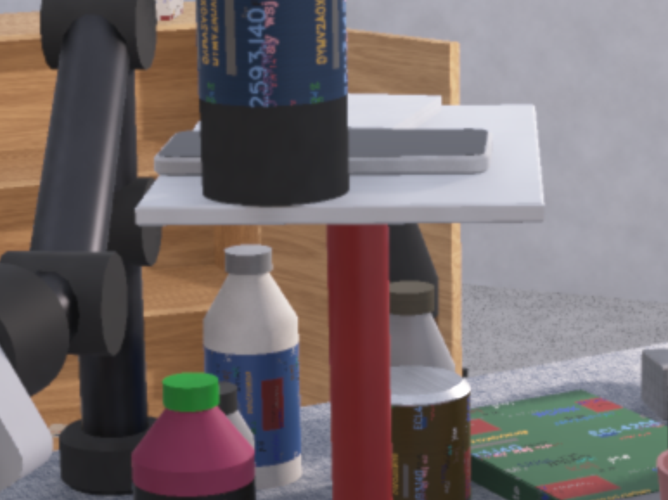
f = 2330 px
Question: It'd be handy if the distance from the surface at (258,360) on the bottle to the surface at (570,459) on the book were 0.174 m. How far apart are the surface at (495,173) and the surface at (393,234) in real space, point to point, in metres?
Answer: It comes to 0.443 m.

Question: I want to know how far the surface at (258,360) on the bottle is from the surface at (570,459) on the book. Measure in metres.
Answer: roughly 0.206 m

